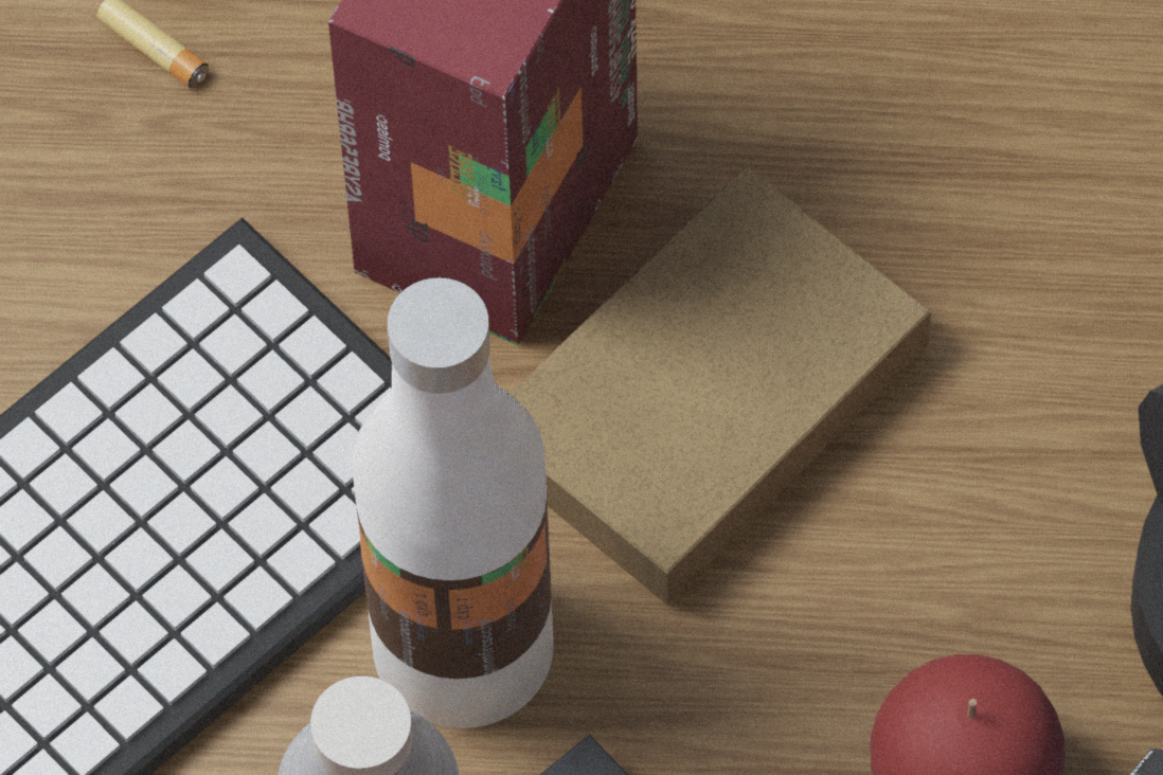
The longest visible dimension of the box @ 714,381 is 0.14 metres.
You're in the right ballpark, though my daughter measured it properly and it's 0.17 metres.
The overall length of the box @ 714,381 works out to 0.17 metres.
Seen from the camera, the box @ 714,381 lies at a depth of 2.43 metres.
